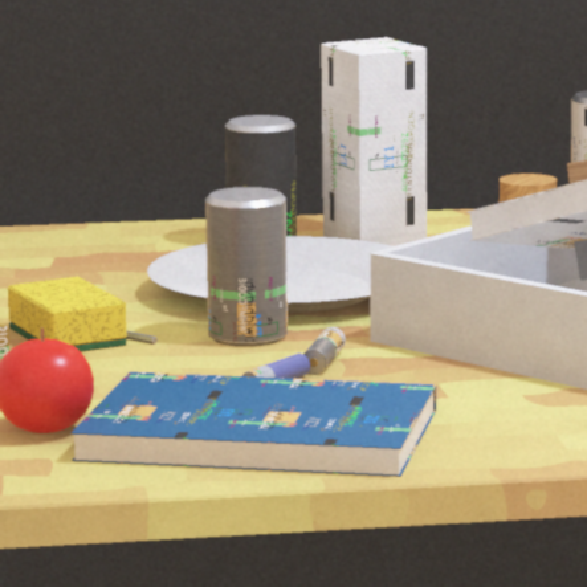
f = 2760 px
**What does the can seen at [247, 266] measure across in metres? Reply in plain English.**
Around 0.06m, I'd say.

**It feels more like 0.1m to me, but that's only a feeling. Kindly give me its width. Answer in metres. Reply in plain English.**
Around 0.06m across.

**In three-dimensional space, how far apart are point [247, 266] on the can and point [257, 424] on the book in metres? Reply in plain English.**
About 0.29m, straight-line.

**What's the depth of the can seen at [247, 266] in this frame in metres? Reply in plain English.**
It's about 2.26m away.

